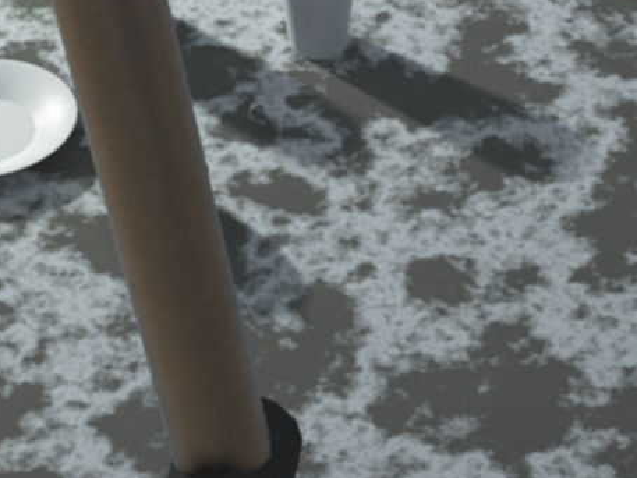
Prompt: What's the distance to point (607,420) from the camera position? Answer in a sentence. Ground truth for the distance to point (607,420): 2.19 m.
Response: Along the camera's viewing axis, point (607,420) is 2.19 m out.

